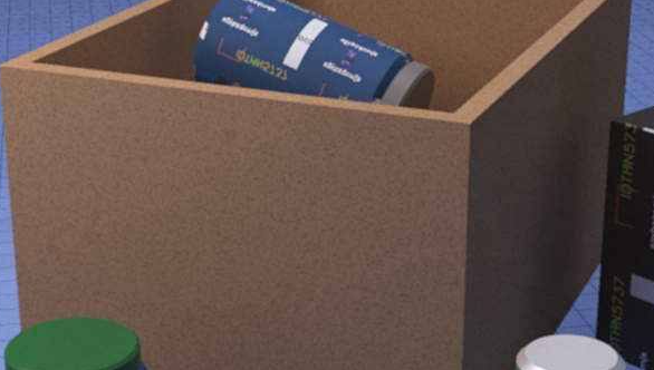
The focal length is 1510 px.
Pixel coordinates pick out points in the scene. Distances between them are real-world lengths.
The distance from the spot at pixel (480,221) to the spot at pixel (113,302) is 24.4 cm.
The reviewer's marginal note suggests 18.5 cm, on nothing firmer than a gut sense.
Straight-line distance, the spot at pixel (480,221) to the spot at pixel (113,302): 24.4 cm.
